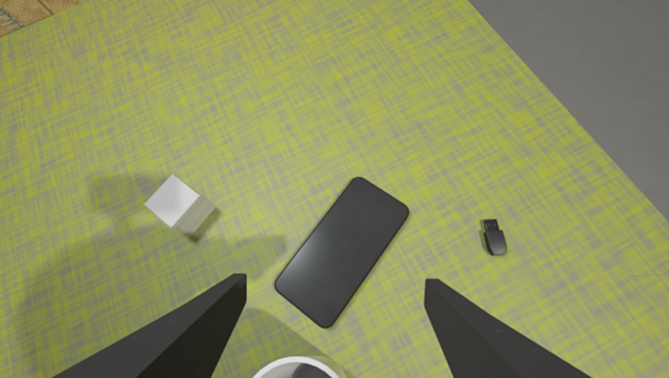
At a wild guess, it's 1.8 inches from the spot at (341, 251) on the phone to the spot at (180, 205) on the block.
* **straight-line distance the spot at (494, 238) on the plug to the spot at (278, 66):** 12.7 inches
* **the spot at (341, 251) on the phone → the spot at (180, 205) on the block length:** 6.5 inches
